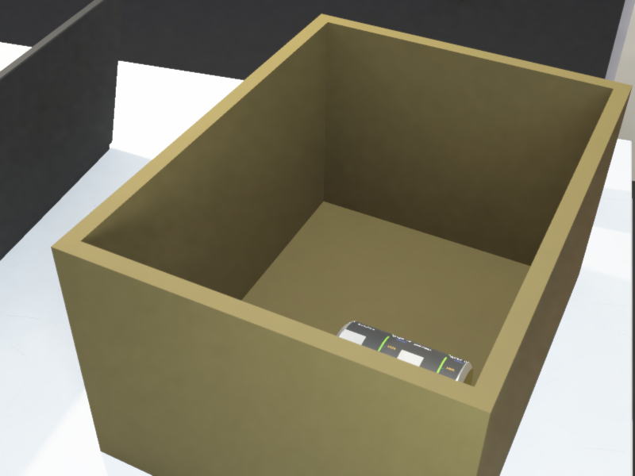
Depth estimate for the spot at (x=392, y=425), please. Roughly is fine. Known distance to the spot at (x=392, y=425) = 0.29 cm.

About 50 cm, going by the photo. Is 0.29 cm a typo?

